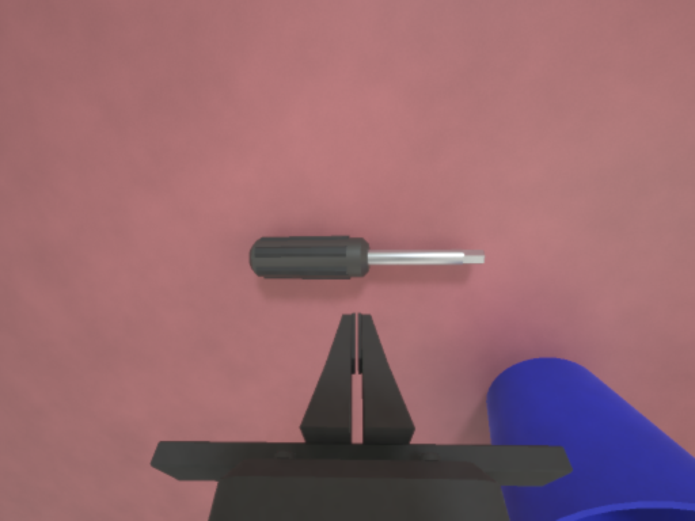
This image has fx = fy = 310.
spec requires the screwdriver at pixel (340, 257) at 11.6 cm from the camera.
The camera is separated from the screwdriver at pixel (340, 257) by 15.3 cm.
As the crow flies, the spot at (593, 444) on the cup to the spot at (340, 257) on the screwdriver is 12.5 cm.
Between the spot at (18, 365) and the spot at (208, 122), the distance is 26.5 cm.
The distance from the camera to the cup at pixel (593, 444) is 11.8 cm.
